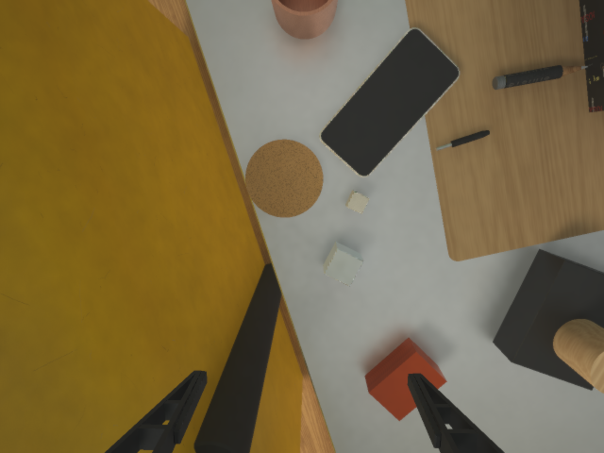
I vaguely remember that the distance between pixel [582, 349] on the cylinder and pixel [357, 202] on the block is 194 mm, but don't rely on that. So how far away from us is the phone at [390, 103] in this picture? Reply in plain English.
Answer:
The z-distance from the camera to the phone at [390, 103] is 423 mm.
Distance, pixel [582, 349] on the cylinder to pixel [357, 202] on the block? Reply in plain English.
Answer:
The segment joining pixel [582, 349] on the cylinder and pixel [357, 202] on the block has a length of 269 mm.
